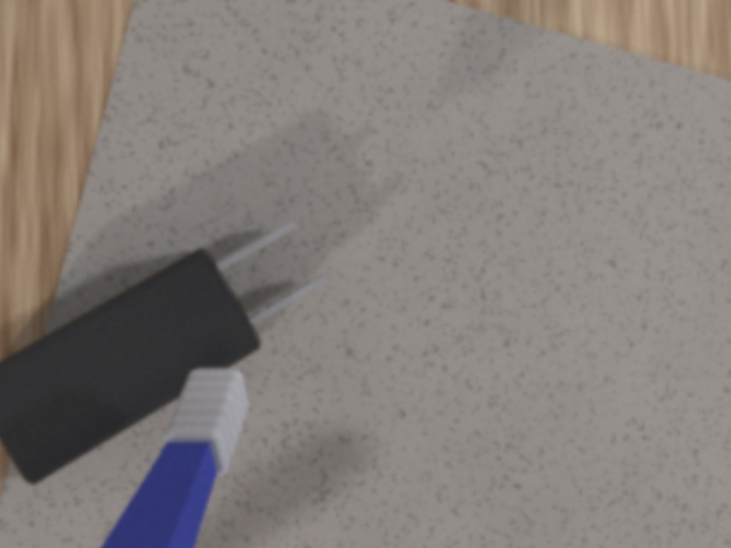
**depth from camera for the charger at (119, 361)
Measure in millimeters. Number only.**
182

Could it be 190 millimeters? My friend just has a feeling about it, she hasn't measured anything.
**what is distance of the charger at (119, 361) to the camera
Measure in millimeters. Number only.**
182

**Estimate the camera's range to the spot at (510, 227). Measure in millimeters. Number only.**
207

